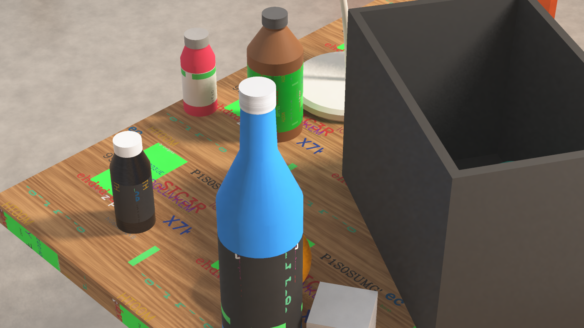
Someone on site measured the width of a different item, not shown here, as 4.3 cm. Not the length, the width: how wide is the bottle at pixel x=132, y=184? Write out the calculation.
Depth: about 116.5 cm
Edges: (111, 184), (151, 180)
Apparent size = sqrt((151 - 111)^2 + (184 - 180)^2) = 40 px
Focal length: about 1100 px
Physical size = depth * apparent size / focal length = 116.5 * 40 / 1100 = 4.2 cm
